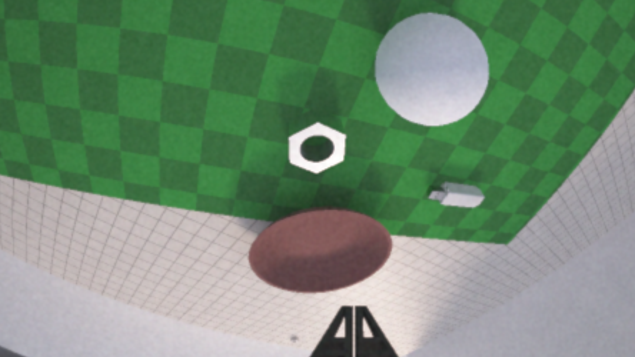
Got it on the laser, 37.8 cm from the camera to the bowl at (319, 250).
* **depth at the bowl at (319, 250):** 37.8 cm
